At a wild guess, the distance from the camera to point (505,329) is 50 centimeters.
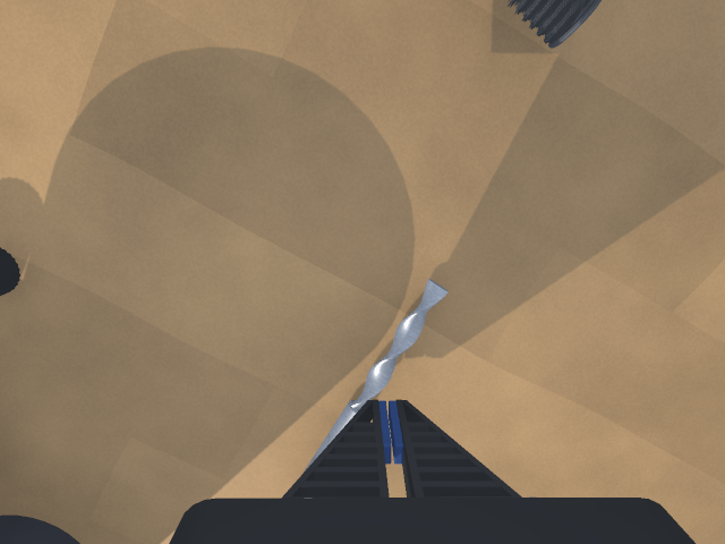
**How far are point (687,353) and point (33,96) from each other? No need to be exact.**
Around 22 centimeters

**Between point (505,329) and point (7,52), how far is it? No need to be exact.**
Around 17 centimeters

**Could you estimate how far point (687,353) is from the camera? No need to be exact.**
Around 15 centimeters

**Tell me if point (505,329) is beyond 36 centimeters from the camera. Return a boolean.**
False

